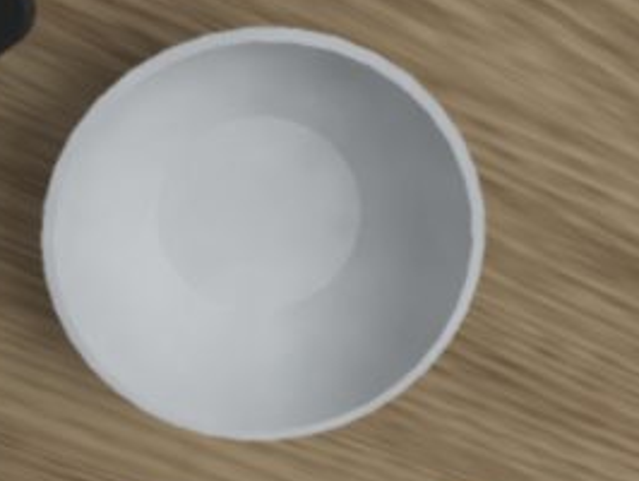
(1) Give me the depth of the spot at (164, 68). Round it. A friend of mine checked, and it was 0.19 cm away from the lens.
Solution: About 0.19m, going by the photo. Is 0.19 cm a typo?
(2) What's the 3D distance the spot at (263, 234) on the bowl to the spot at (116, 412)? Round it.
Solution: 0.08m
